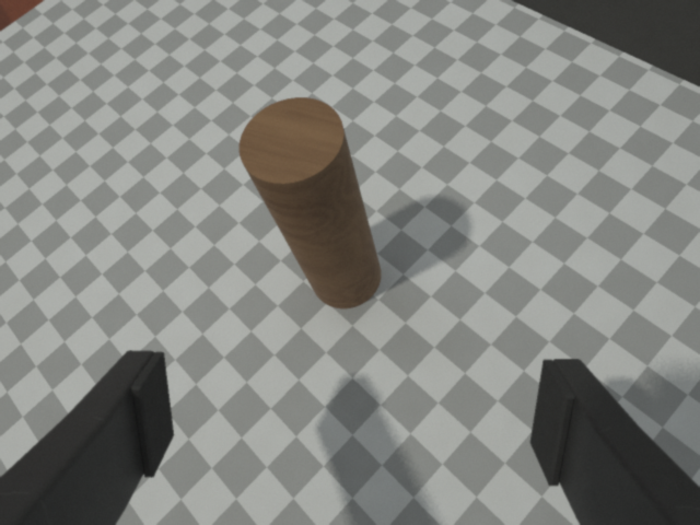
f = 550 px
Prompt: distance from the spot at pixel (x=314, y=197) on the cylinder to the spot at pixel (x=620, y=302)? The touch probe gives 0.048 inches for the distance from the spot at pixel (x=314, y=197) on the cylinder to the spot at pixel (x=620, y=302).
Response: 0.048 inches can't be right. It looks like about 4.8 inches.

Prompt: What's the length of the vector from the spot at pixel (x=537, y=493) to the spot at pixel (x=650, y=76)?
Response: It's about 7.1 inches.

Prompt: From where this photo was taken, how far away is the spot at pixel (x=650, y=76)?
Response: 9.3 inches or so.

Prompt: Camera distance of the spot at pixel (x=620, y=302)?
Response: Roughly 7.6 inches.

